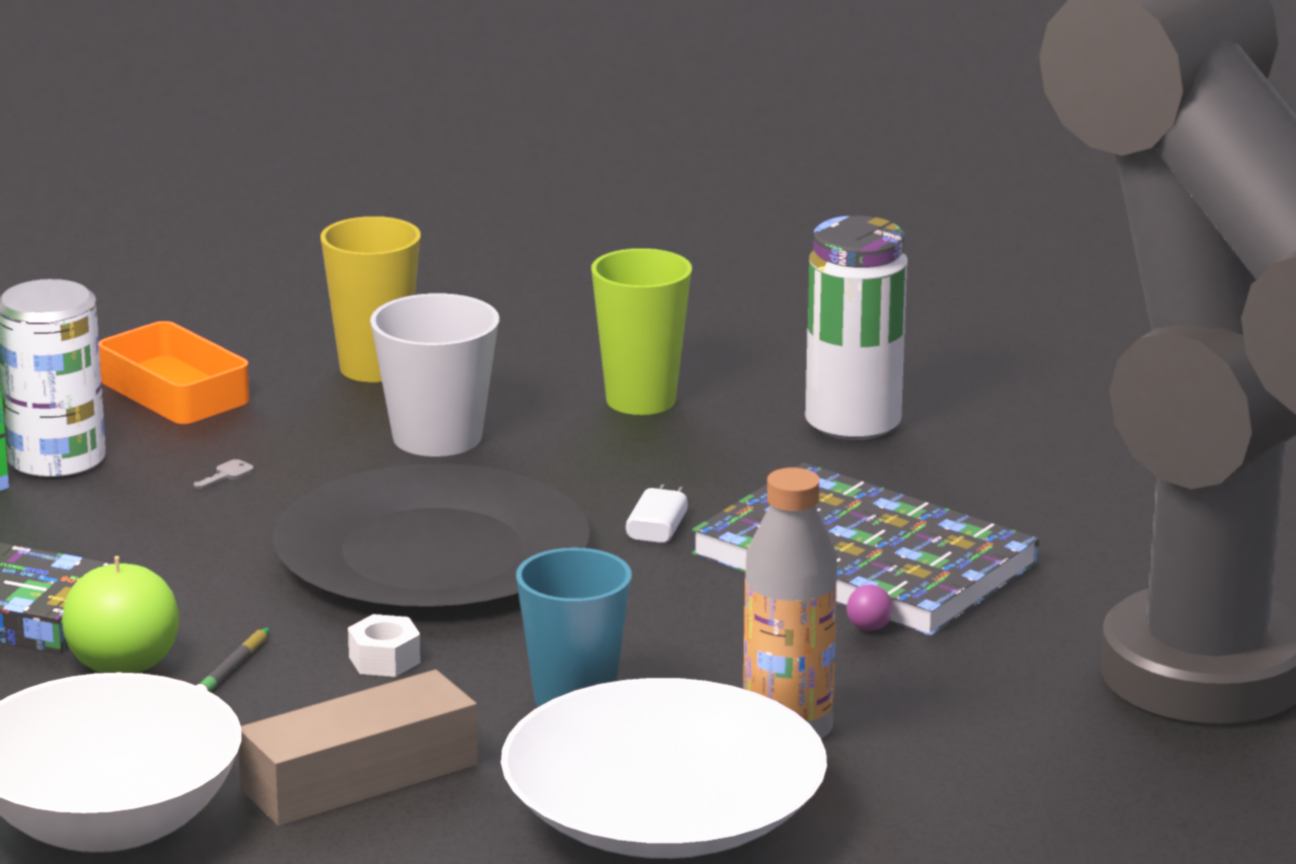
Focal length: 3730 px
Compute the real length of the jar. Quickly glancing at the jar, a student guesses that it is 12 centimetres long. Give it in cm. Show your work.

Depth ≈ 255.9 cm
Edge pixels: (853, 439), (859, 216)
Span in the image = √((859 - 853)² + (439 - 216)²) = 223 px
Real span = depth × span in the image / focal length = 255.9 × 223 / 3730 = 15.3 cm
